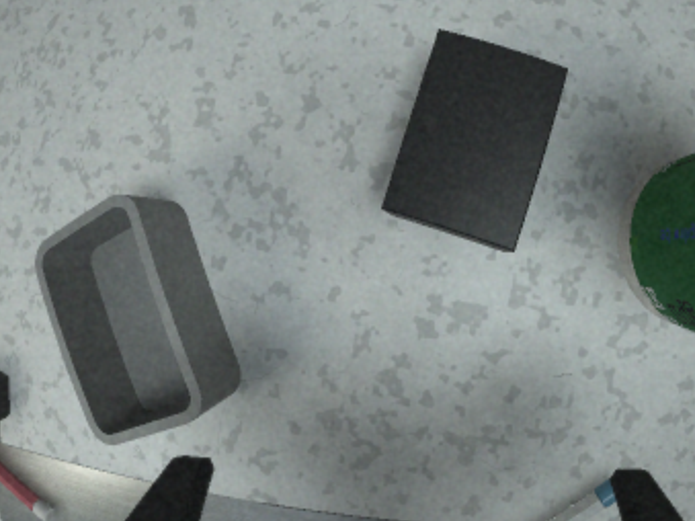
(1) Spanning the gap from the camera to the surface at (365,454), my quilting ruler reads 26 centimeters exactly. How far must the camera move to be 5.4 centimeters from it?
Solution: 20.6 centimeters.
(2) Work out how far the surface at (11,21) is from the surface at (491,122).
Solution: 39.1 centimeters.
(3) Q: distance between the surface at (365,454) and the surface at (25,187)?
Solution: 30.7 centimeters.
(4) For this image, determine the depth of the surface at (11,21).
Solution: 31.5 centimeters.
